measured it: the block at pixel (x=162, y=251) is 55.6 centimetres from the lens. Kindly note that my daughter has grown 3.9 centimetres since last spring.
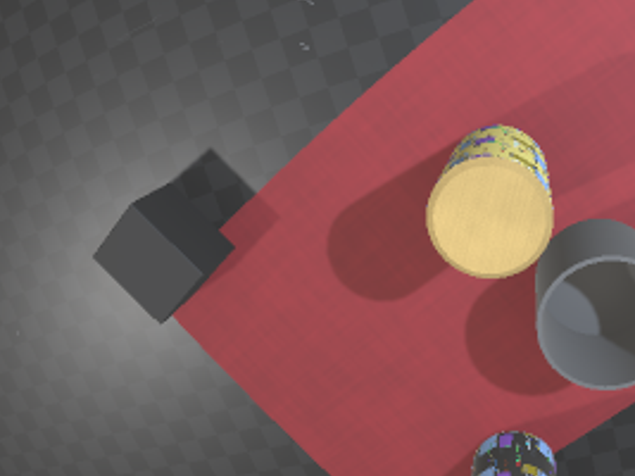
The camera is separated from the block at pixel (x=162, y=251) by 55.6 centimetres.
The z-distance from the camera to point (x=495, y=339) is 57.7 centimetres.
